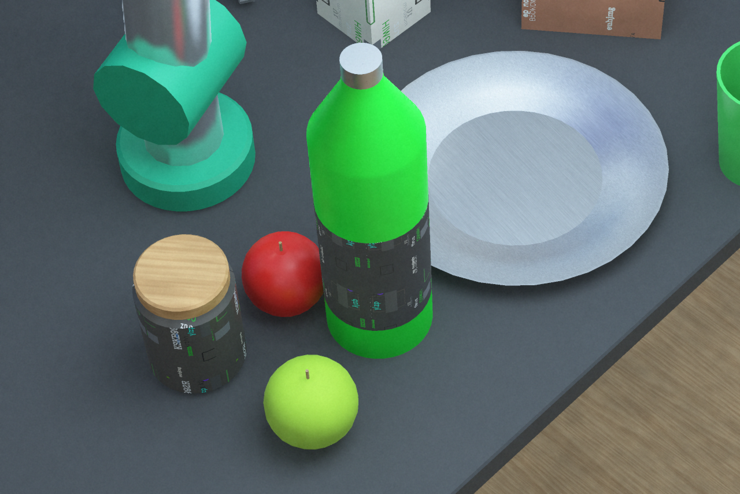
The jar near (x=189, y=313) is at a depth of 4.9 ft.
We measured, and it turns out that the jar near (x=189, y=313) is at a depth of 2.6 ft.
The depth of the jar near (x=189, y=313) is 2.6 ft.
